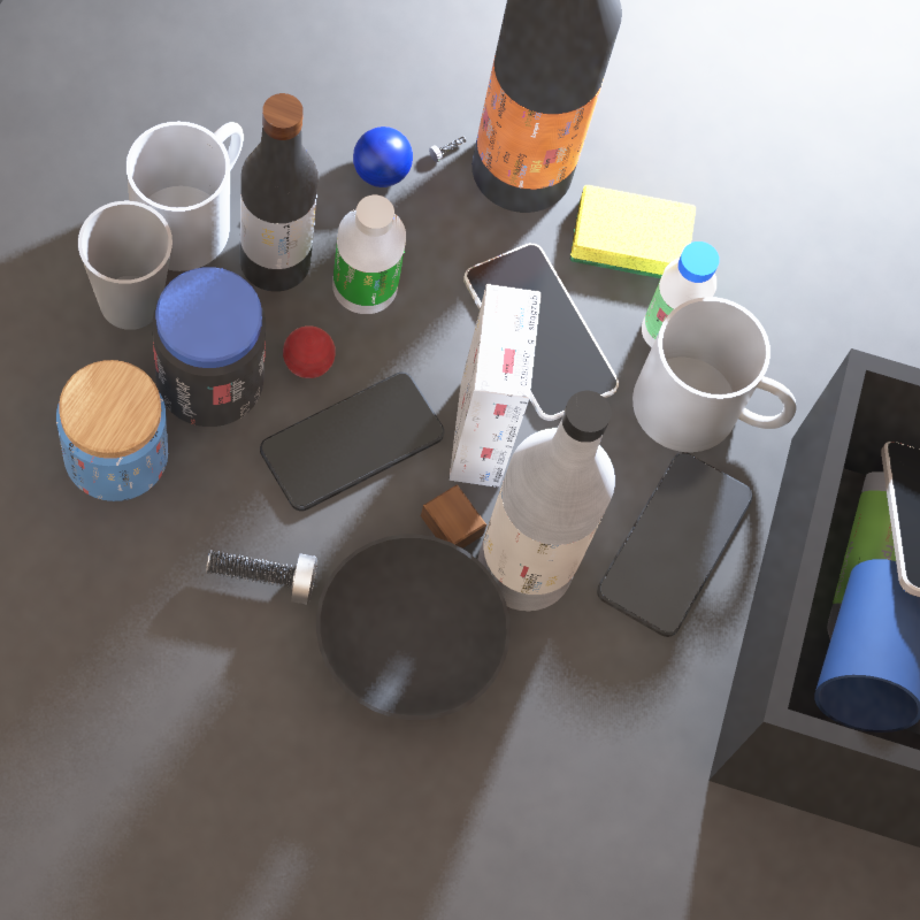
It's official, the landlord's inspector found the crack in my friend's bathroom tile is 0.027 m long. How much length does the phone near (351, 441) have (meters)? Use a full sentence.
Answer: The true length of the phone near (351, 441), not its pixel size, is 0.14 m.
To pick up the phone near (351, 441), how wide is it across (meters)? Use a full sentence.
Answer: The width of the phone near (351, 441) is 0.07 m.
